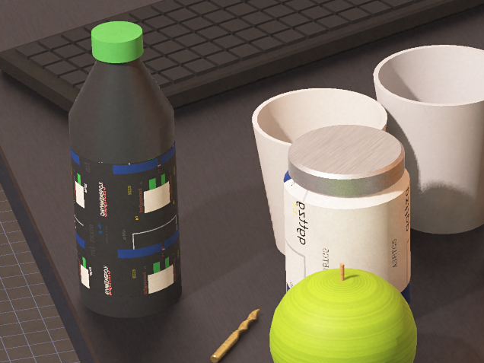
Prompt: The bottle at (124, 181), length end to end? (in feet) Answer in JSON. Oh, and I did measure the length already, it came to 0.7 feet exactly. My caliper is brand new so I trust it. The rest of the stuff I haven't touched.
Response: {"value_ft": 0.7}

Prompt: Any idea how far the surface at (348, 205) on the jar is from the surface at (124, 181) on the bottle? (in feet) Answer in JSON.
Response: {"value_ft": 0.5}

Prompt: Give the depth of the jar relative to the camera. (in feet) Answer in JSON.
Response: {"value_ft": 7.4}

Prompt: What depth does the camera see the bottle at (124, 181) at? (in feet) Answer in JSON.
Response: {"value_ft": 7.4}

